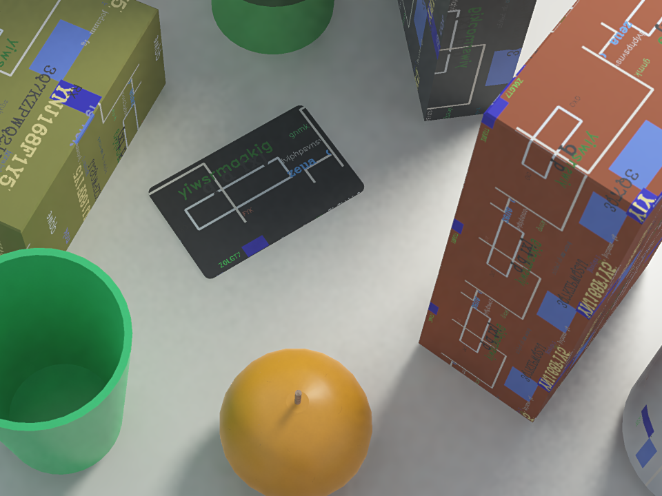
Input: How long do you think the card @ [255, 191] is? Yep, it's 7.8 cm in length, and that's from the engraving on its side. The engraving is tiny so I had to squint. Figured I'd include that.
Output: It's 7.8 cm long.
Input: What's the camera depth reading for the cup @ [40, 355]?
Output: 56.6 cm from the camera.
